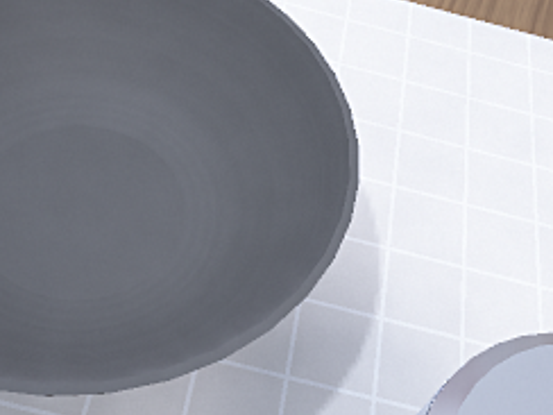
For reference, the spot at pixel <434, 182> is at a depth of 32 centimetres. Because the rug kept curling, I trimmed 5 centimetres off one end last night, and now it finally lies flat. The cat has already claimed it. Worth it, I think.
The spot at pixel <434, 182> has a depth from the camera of 32 centimetres.
